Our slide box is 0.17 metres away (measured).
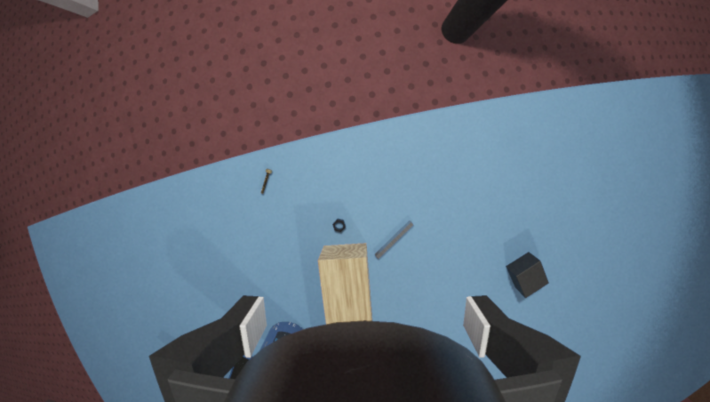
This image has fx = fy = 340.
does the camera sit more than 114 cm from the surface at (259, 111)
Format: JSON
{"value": false}
